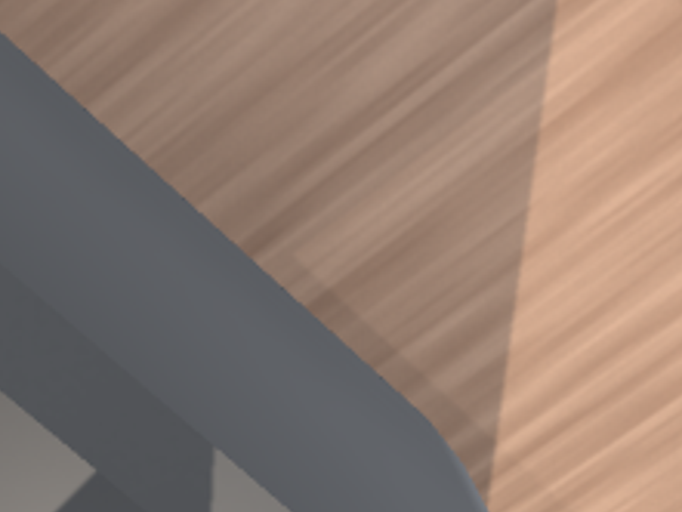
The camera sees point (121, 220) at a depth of 15 cm.
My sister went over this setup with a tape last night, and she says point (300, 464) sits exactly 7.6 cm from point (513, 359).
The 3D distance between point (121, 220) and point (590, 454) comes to 8.5 cm.
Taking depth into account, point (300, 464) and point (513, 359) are 7.6 cm apart.
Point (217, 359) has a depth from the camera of 13.7 cm.
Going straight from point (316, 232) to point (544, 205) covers 2.9 cm.
